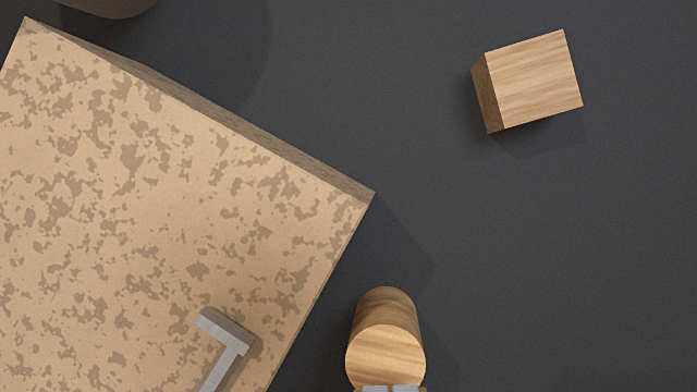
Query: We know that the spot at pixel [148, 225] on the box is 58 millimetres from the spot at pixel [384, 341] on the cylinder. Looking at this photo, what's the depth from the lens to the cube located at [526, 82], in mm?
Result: About 110 mm.
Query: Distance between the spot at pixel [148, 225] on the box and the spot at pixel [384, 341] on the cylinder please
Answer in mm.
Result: 58 mm.
